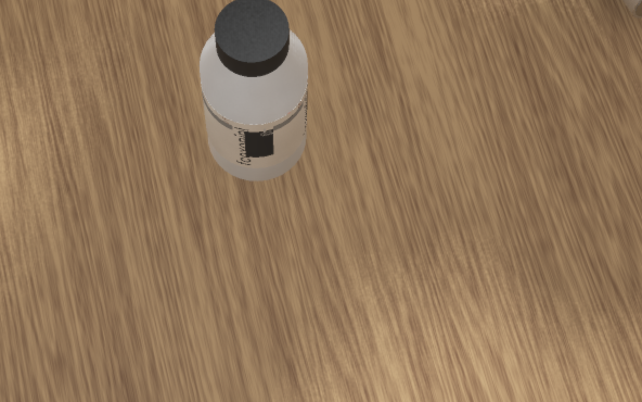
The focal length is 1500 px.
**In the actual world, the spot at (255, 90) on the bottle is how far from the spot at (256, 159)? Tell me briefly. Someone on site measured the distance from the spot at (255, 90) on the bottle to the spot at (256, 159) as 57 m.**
Roughly 57 mm. The 57 m figure must have the wrong number or unit.

